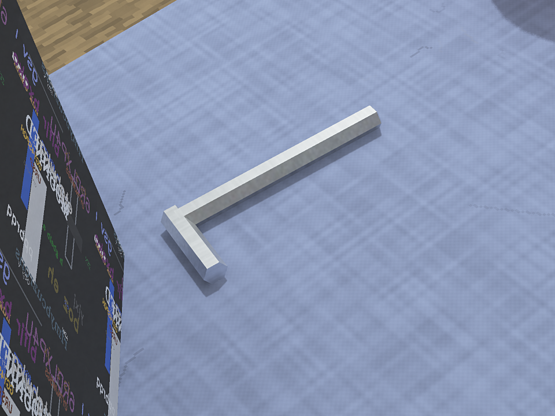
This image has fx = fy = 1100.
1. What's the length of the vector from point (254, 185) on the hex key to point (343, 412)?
Roughly 74 mm
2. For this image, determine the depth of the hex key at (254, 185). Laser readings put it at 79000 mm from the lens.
That 79000 mm doesn't fit this picture. I'd estimate 294 mm.
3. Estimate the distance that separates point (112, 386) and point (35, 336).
Roughly 53 mm
